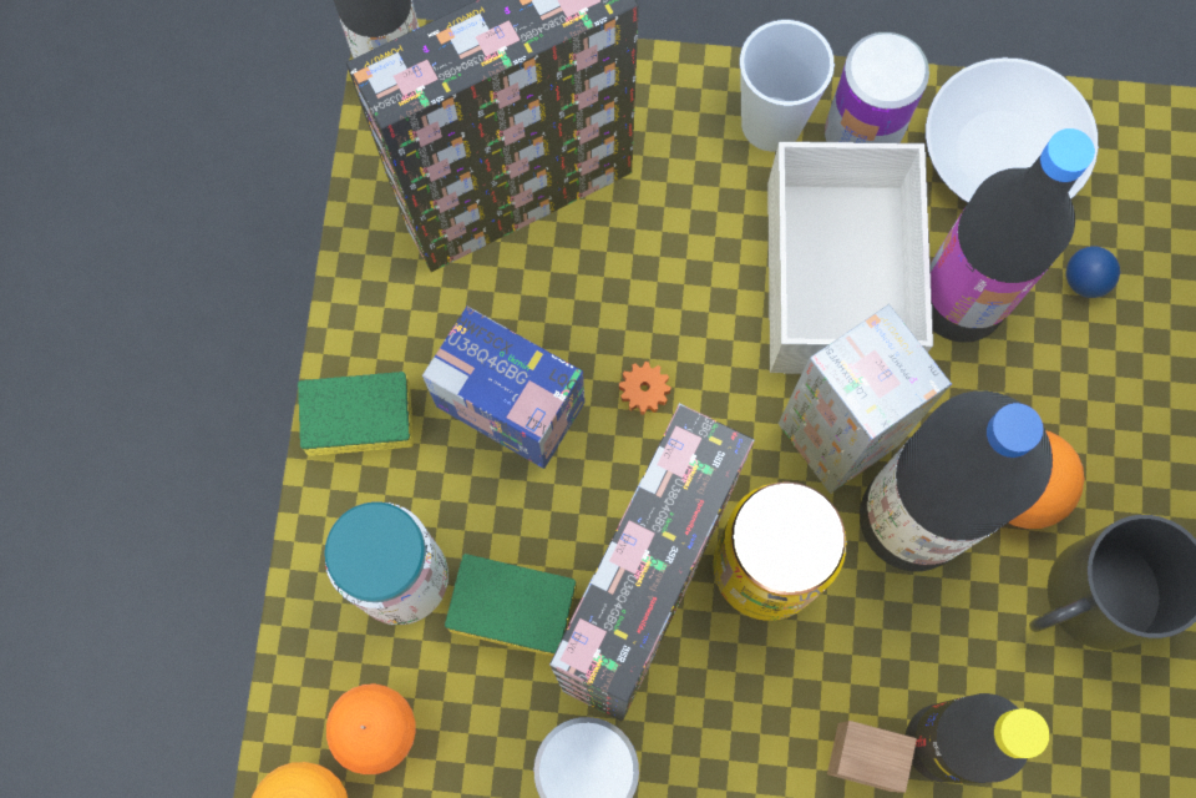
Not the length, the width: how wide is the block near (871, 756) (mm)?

Around 57 mm, I'd say.

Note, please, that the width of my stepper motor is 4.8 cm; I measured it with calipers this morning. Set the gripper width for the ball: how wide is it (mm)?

About 41 mm.

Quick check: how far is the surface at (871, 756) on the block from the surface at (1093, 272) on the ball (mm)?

Somewhere around 433 mm.

